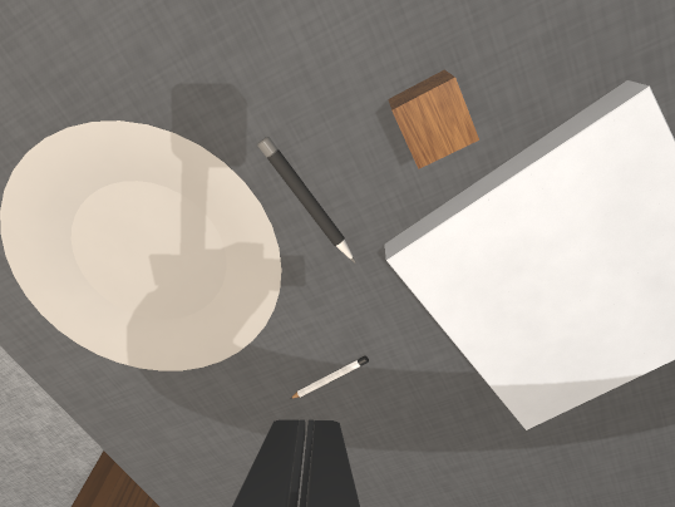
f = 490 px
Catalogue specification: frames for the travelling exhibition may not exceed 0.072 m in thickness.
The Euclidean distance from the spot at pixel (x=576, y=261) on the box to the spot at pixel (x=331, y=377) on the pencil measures 0.227 m.
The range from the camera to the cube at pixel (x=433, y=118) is 0.304 m.
